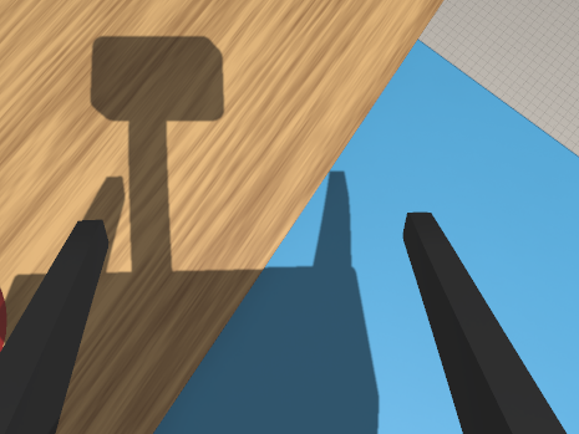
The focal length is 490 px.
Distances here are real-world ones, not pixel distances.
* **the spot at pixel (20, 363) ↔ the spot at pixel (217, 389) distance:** 4.6 inches
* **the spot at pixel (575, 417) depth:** 8.3 inches
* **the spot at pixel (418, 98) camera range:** 9.5 inches
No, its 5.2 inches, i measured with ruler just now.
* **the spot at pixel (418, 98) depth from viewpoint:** 5.2 inches
